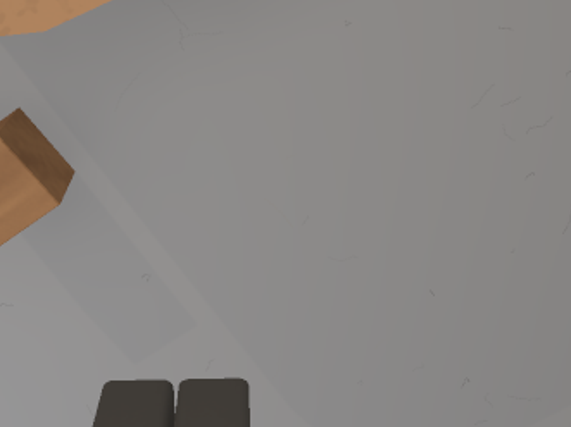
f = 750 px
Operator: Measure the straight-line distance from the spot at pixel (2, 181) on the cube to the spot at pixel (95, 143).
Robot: 29 mm.
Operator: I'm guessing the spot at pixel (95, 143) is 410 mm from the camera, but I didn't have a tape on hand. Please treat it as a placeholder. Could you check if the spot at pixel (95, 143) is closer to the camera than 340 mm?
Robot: Yep.
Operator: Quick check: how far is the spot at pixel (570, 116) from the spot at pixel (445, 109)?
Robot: 34 mm.
